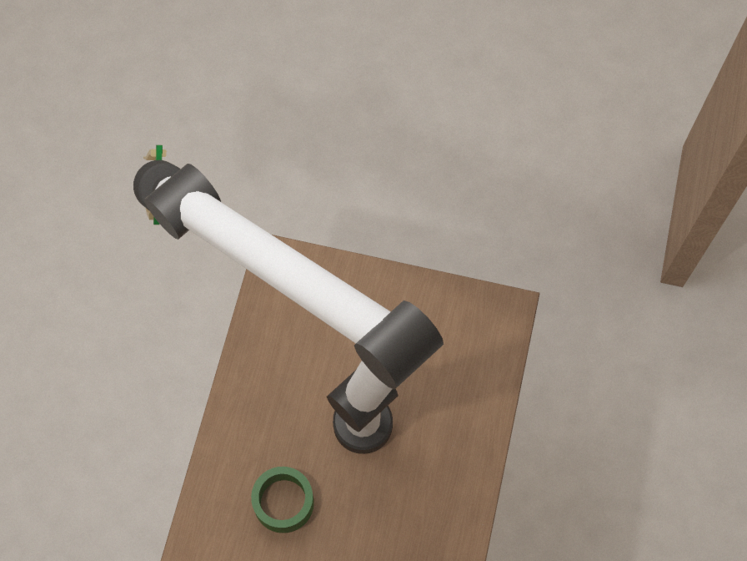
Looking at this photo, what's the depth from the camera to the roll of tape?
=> 206 cm
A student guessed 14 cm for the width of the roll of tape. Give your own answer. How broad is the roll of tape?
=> 10 cm
